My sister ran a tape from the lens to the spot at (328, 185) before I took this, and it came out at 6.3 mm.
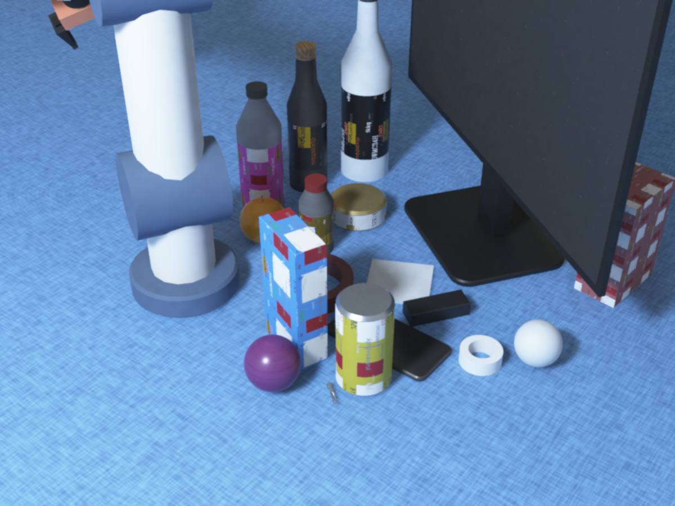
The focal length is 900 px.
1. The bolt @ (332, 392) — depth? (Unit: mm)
1048 mm
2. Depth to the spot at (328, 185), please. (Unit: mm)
6.3 mm can't be right. It looks like about 1419 mm.
